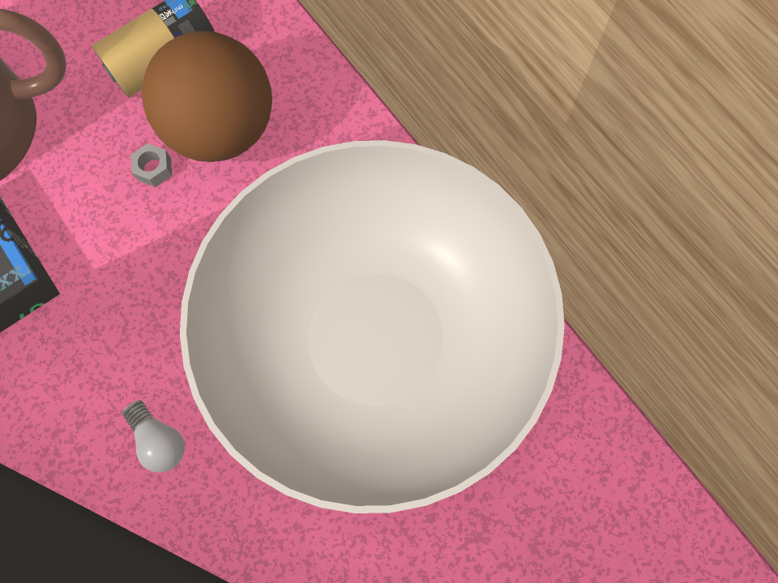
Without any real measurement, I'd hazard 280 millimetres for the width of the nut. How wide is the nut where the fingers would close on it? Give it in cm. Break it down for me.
Distance from the camera ≈ 41.7 cm
Edges: (135, 176), (168, 154)
Size in the image = √((168 − 135)² + (176 − 154)²) = 40 px
Focal length ≈ 760 px
Actual size = distance from the camera × size in the image ÷ focal length = 41.7 × 40 ÷ 760 = 2.2 cm
